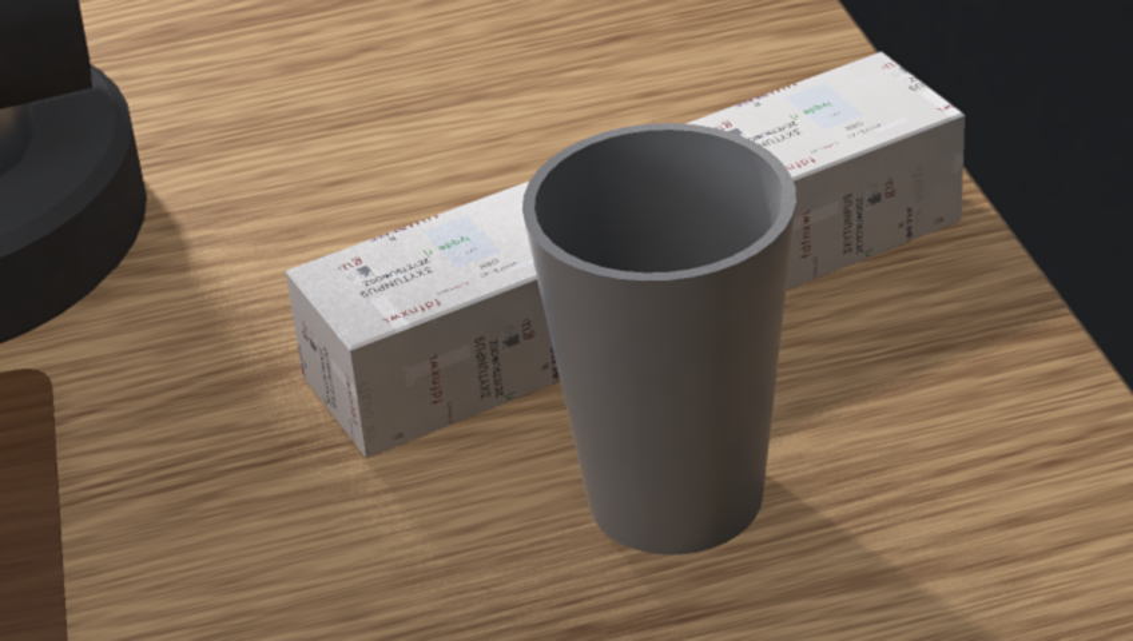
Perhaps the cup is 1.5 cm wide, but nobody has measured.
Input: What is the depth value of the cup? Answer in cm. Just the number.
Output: 59.5
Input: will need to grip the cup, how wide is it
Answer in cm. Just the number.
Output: 5.7
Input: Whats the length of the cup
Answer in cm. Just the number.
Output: 10.7
